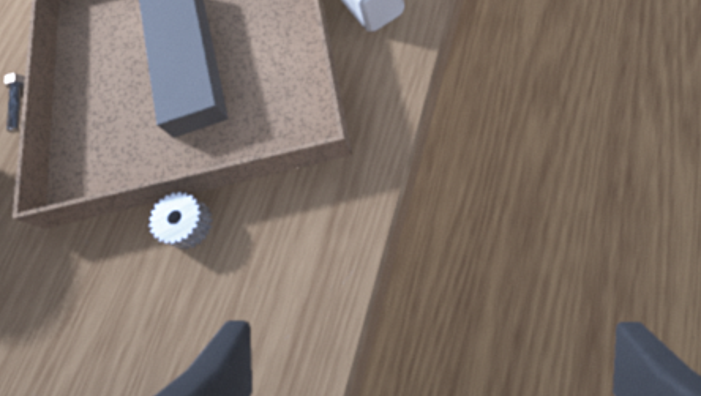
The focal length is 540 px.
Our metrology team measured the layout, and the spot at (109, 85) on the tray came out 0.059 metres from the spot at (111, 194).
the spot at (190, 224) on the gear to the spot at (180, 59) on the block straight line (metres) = 0.068
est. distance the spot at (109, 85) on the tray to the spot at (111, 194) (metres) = 0.059
